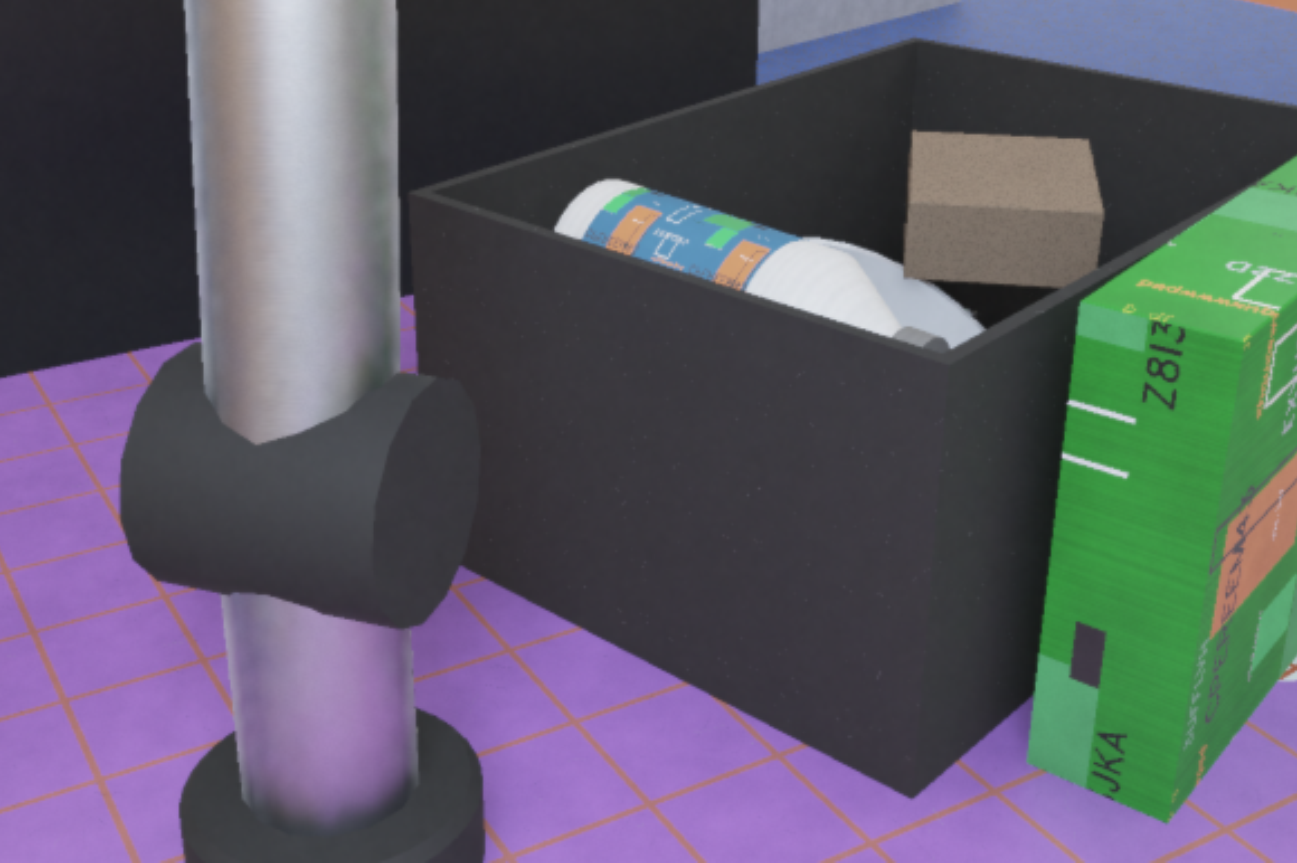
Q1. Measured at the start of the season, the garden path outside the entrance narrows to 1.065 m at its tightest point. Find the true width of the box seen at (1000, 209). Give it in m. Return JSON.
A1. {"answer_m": 0.087}

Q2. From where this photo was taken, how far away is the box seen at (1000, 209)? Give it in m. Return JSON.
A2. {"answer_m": 0.748}

